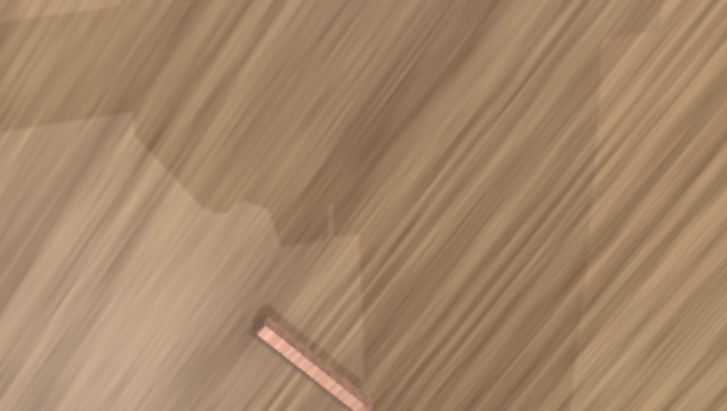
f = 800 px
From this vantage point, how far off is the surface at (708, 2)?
Approx. 16.4 cm.
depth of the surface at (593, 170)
Approx. 17.2 cm.
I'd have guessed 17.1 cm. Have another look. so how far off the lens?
Approx. 17.2 cm.
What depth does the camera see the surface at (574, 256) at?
Approx. 17.9 cm.
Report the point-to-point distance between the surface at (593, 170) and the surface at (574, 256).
Approx. 2 cm.
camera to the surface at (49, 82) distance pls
Approx. 14.1 cm.
